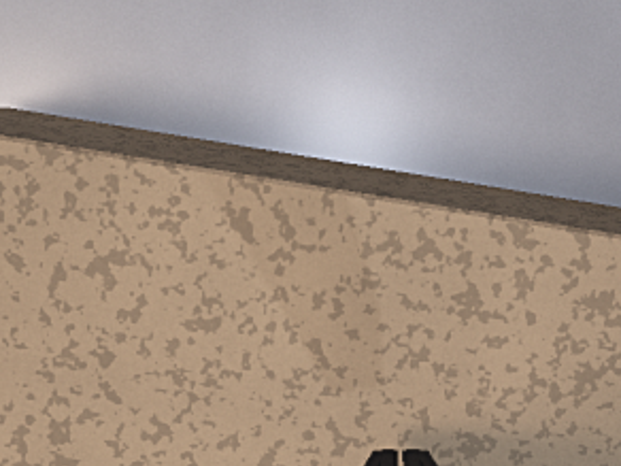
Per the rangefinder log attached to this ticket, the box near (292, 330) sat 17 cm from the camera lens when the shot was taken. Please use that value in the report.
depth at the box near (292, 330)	17 cm
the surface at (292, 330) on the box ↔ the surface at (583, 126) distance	11 cm
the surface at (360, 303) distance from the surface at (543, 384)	5 cm
